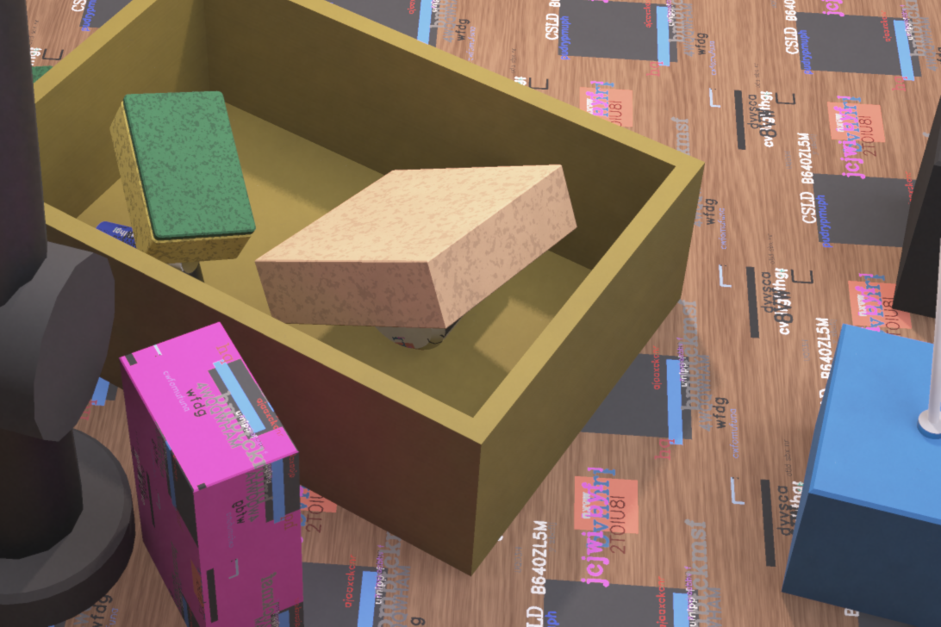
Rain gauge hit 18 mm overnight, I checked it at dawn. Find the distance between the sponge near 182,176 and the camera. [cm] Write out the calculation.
Actual size ≈ 7.3 cm
Edges: (123, 189), (240, 163)
Apparent size = √((240 - 123)² + (189 - 163)²) = 120 px
Focal length ≈ 1980 px
Distance = focal length · actual size / apparent size = 1980 · 7.3 / 120 = 120.5 cm
